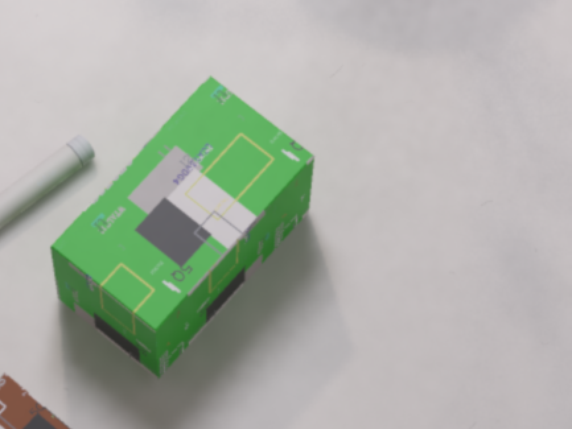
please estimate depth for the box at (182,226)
1.33 meters
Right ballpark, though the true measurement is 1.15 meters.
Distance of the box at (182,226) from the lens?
1.15 meters
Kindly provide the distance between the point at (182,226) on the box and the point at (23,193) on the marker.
0.1 meters
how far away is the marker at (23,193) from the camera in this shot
1.22 meters
